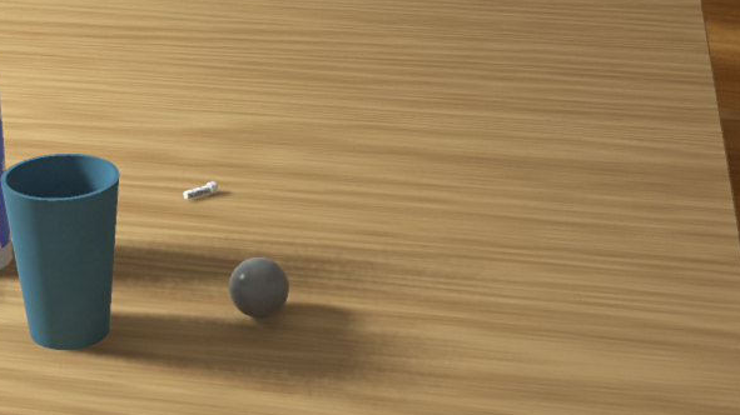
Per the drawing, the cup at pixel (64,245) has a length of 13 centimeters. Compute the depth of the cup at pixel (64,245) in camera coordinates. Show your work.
True size ≈ 13.0 cm (your figure)
Edges: (59, 154), (59, 349)
Size in the image = 349 − 154 = 195 px
Focal length ≈ 1610 px
Depth = focal length × true size / size in the image = 1610 × 13.0 / 195 = 107.3 cm
